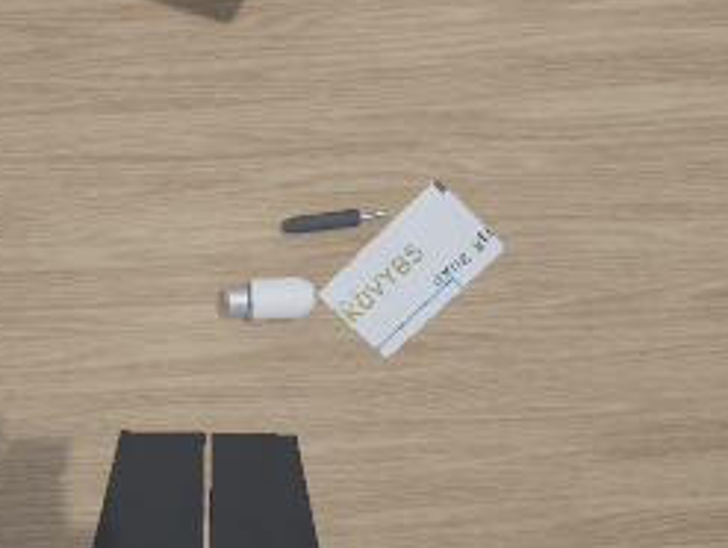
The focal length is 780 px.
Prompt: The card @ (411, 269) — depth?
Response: 16.7 in

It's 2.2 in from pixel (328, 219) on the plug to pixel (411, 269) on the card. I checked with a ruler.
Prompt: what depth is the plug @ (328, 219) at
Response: 15.9 in

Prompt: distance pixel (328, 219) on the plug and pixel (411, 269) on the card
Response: 2.2 in

